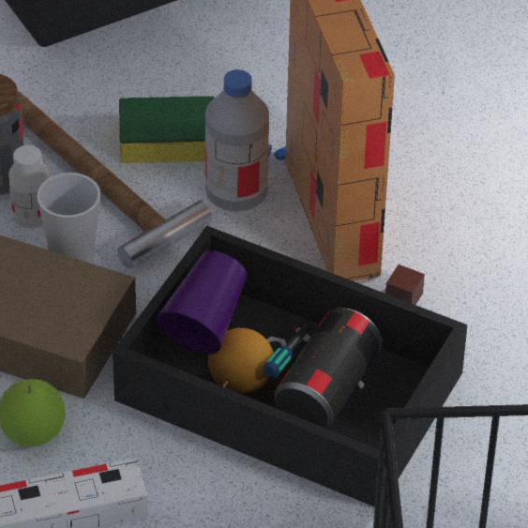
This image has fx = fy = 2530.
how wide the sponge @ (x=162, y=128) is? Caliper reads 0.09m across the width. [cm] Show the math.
Physical span = 9.0 cm (your figure)
So the width is 9.0 cm.
